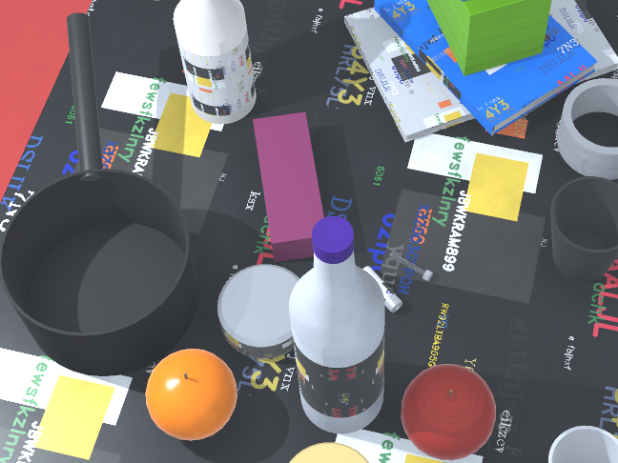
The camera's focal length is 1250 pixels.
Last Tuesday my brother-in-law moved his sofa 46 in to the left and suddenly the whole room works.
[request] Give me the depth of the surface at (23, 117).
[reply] Around 97 in.
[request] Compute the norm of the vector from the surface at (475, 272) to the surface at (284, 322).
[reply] Around 7.7 in.
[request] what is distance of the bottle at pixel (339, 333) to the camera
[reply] Around 37.9 in.
